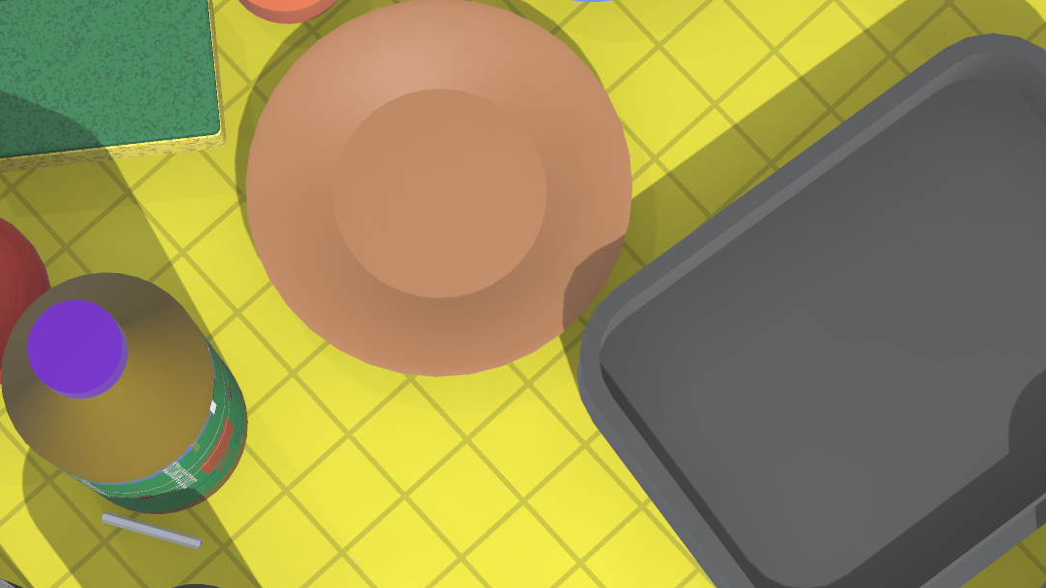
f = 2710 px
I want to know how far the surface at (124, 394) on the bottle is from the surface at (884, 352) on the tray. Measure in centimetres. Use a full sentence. Going straight from the surface at (124, 394) on the bottle to the surface at (884, 352) on the tray covers 33 cm.
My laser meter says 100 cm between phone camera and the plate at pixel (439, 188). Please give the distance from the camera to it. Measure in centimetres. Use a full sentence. The plate at pixel (439, 188) sits 100 cm from the camera.
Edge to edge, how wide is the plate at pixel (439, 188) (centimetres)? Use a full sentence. The span of the plate at pixel (439, 188) from edge to edge is 14 cm.
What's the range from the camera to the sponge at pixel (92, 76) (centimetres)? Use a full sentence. In camera coordinates, the sponge at pixel (92, 76) has a depth of 98 cm.
